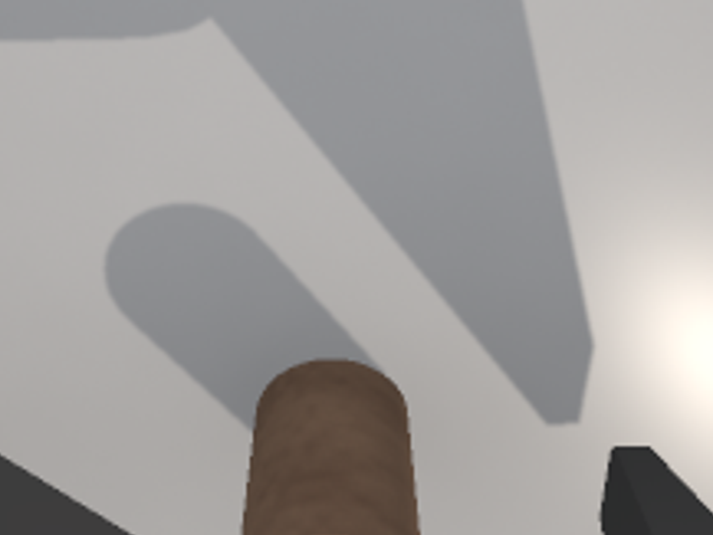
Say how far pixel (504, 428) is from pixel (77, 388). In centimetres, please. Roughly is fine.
Around 7 cm.
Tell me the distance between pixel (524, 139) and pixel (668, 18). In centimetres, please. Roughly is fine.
Around 2 cm.
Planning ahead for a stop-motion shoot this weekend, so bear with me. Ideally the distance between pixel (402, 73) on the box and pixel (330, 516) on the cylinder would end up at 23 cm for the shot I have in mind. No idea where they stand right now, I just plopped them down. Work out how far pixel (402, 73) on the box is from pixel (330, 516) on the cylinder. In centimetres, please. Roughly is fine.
Around 6 cm.
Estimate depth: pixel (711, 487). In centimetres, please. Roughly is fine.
Around 15 cm.
